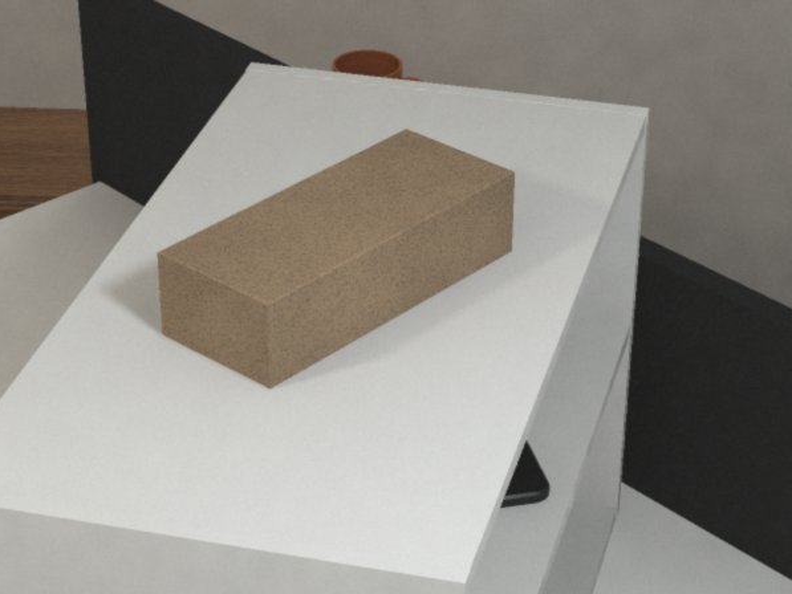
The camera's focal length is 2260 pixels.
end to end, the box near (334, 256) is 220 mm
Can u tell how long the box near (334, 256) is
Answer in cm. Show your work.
Real size ≈ 22.0 cm, as given
Answer: 22.0 cm
